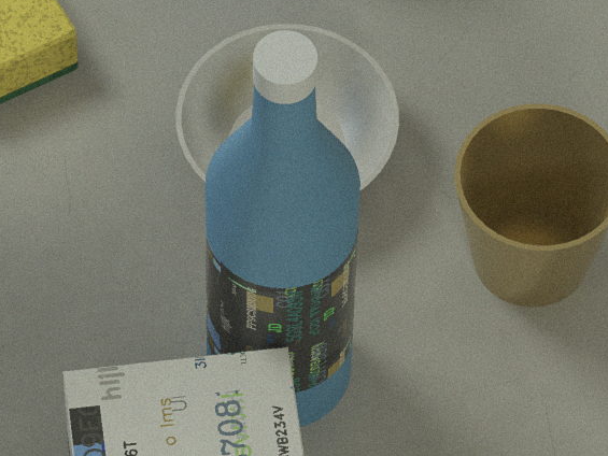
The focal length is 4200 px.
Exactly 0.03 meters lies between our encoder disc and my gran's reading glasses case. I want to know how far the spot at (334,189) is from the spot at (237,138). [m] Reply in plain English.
Roughly 0.05 meters.
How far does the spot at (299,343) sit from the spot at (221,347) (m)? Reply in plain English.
Close to 0.05 meters.
